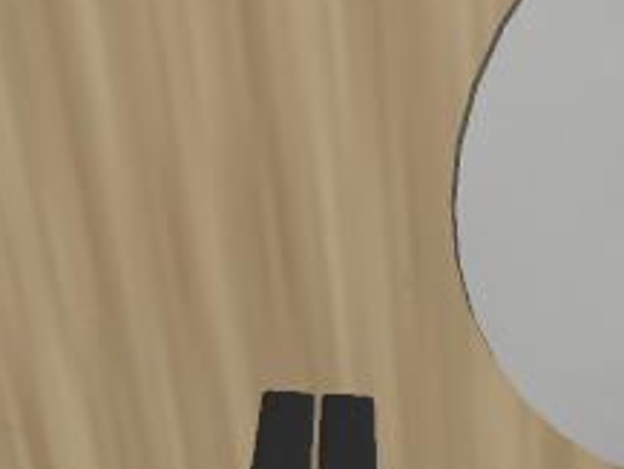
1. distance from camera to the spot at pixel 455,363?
14.1 cm
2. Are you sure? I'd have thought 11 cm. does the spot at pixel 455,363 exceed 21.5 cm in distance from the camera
No
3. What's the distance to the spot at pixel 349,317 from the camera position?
13.8 cm
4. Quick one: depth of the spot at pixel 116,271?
13.5 cm
